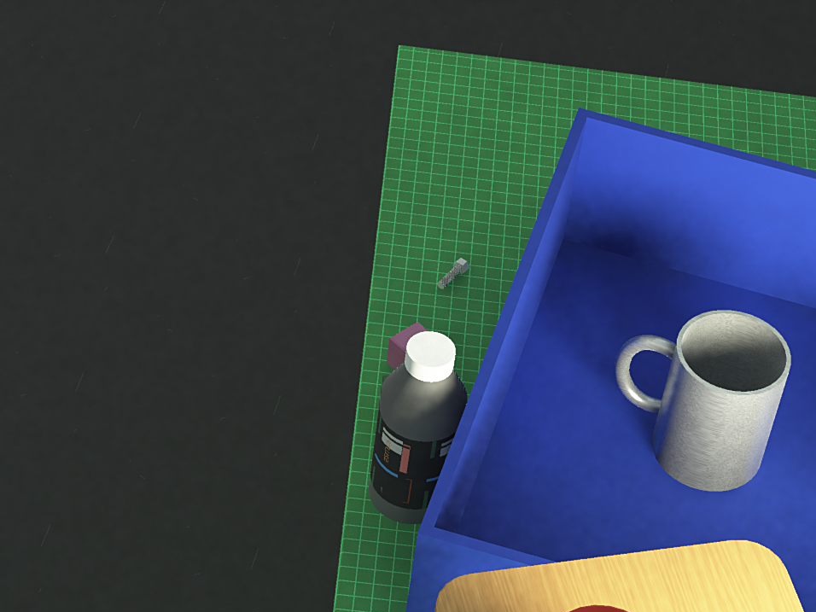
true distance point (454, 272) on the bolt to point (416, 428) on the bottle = 0.8ft
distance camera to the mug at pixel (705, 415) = 5.2ft
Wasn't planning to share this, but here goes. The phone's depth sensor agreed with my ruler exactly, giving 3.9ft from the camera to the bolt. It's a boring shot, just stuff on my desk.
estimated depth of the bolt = 3.9ft
